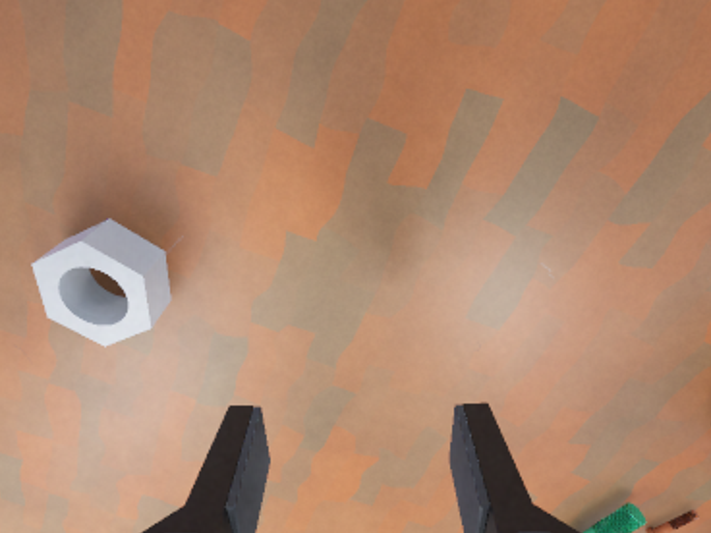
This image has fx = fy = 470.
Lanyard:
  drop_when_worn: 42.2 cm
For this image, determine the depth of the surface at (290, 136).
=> The depth is 13.2 cm.
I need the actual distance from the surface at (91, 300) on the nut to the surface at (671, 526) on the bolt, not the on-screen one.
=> About 25.3 cm, straight-line.
